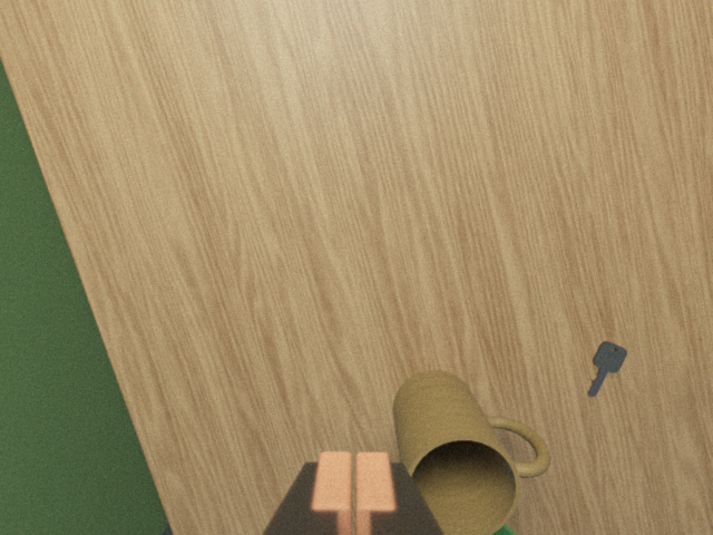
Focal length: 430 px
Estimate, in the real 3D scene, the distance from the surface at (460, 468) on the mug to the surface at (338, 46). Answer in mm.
About 358 mm.
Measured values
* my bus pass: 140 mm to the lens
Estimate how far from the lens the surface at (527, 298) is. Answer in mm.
About 377 mm.
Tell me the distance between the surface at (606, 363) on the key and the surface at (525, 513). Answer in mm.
About 159 mm.
